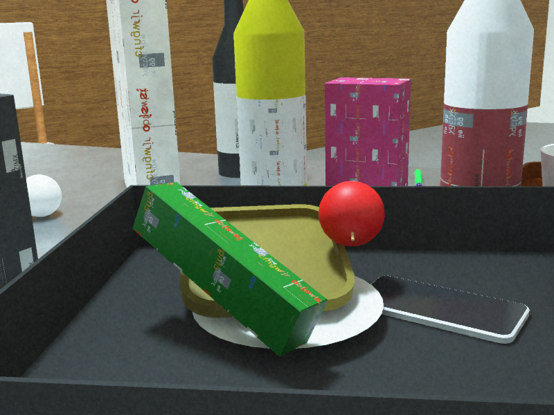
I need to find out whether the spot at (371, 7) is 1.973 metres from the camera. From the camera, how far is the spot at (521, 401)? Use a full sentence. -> The spot at (521, 401) is at a depth of 0.326 metres.
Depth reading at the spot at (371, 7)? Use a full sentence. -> The distance between the lens and the spot at (371, 7) is 4.15 metres.
